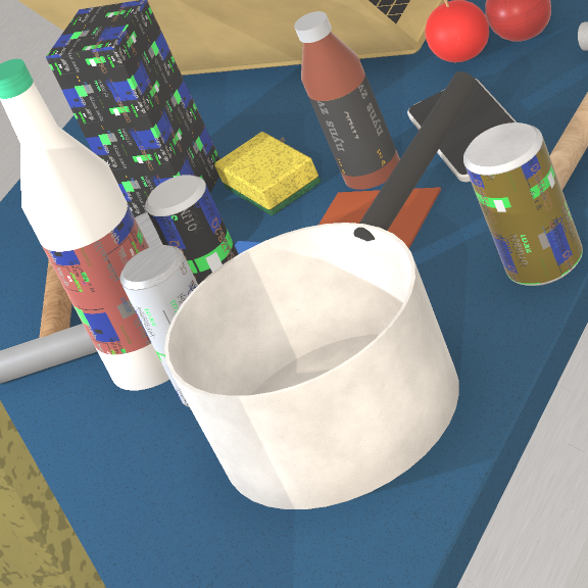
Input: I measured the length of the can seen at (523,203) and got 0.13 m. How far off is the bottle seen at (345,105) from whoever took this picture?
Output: approximately 1.83 m
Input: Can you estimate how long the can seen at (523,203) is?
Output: 0.13 m
